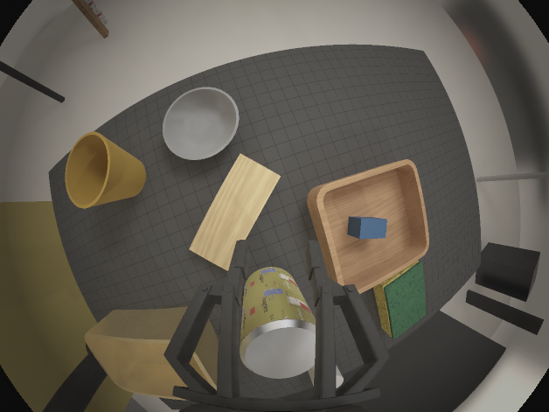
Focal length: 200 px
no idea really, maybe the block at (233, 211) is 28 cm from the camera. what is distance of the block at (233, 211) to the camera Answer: The depth is 20.5 cm.
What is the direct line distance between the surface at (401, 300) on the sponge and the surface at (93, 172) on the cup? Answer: I'd say 43.7 cm.
